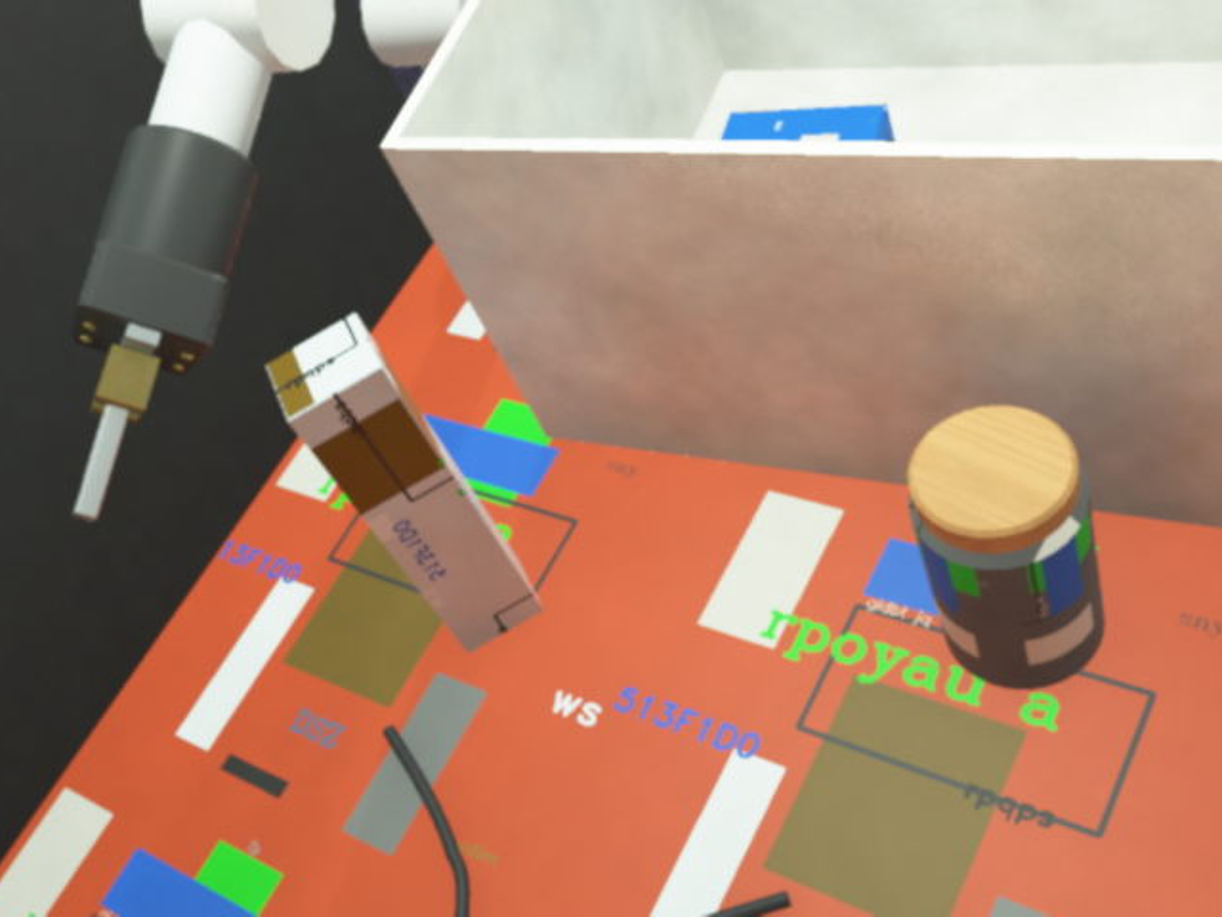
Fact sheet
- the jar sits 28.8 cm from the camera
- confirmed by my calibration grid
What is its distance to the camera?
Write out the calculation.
Distance from the camera = 28.8 cm (given)
So the depth is 28.8 cm.
